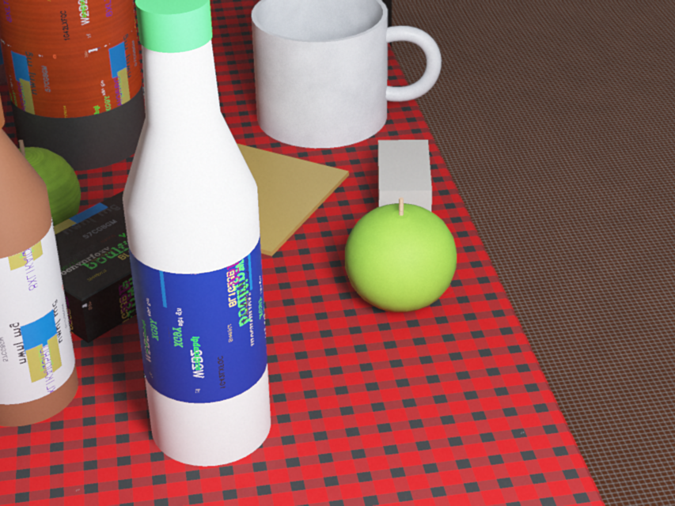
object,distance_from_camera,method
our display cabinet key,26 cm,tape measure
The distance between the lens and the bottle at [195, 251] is 58.2 cm.
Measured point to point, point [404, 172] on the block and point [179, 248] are 26.1 cm apart.
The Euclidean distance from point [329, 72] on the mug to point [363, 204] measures 9.4 cm.
